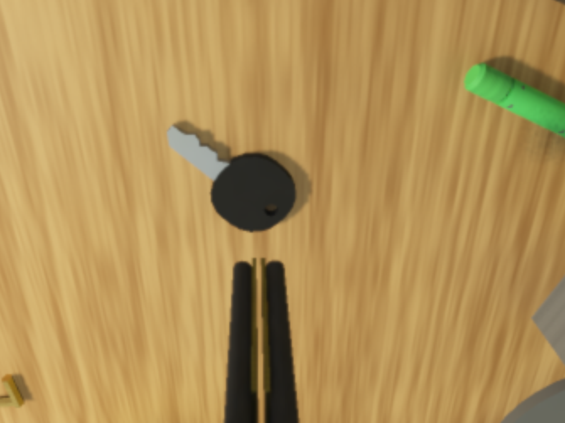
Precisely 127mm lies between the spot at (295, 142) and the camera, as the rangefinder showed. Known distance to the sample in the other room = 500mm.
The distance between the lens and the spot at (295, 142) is 127mm.
